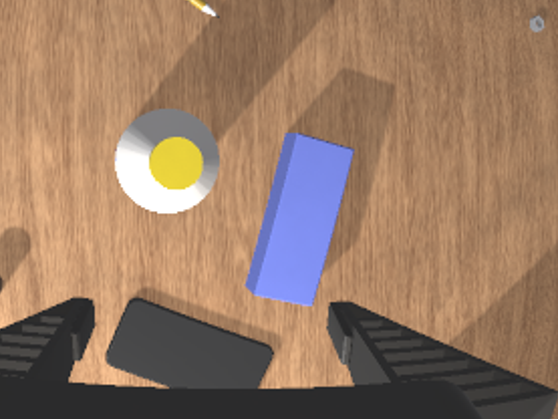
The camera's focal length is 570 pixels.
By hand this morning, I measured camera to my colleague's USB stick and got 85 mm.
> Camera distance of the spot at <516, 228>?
603 mm
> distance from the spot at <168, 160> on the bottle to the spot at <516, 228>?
446 mm
